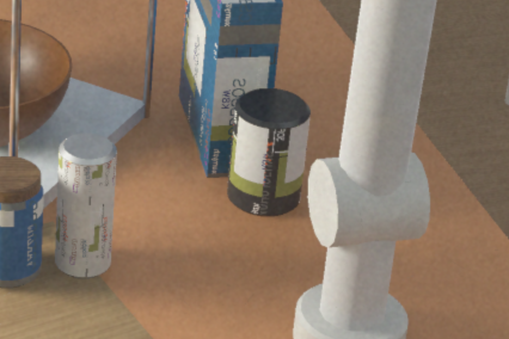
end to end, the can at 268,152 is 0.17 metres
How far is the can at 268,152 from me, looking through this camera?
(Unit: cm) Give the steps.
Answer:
Actual span ≈ 17.0 cm (given)
Opposite edges: (263, 215), (274, 89)
Span in the image = √((274 - 263)² + (215 - 89)²) = 126 px
Focal length ≈ 1860 px
Distance from the camera = focal length × actual span / span in the image = 1860 × 17.0 / 126 = 251.0 cm
